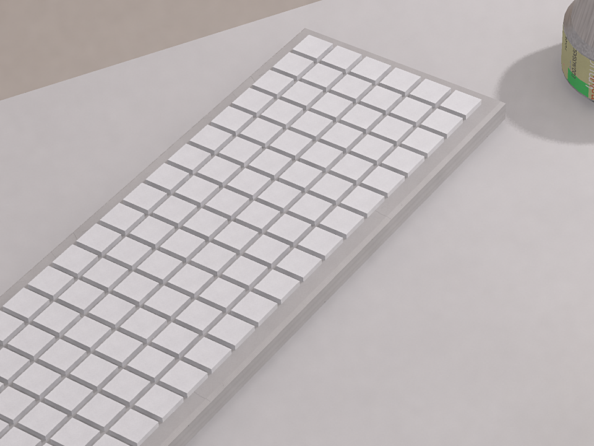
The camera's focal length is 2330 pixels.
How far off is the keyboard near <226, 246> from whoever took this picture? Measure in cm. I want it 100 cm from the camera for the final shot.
115.6 cm
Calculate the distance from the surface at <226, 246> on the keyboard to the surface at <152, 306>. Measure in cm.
5.7 cm
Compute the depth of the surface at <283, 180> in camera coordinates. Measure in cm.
119.4 cm
